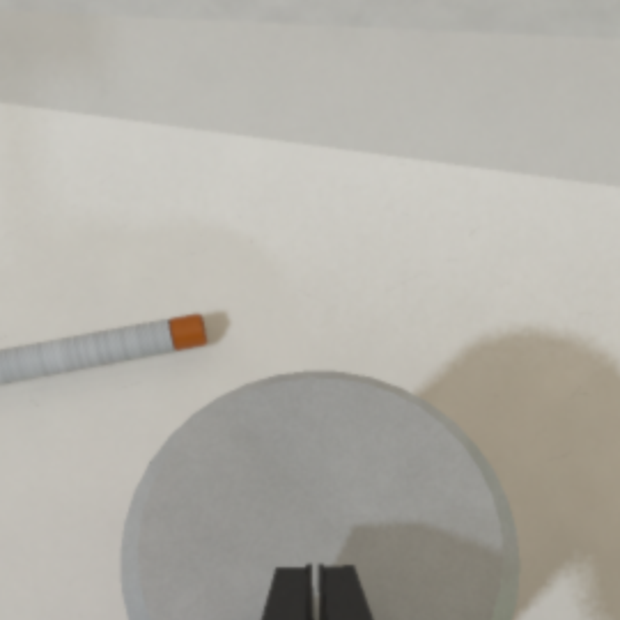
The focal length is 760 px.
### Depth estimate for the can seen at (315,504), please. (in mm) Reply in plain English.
The can seen at (315,504) sits 137 mm from the camera.

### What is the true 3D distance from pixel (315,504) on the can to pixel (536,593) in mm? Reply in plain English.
A straight line from pixel (315,504) on the can to pixel (536,593) would be 132 mm long.

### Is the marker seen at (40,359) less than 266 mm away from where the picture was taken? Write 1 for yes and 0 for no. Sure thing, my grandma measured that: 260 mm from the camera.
1

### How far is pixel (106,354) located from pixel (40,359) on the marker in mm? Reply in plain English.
Measured in 3D, the distance from pixel (40,359) on the marker to pixel (106,354) is 22 mm.

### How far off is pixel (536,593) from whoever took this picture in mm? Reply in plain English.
The depth of pixel (536,593) is 225 mm.

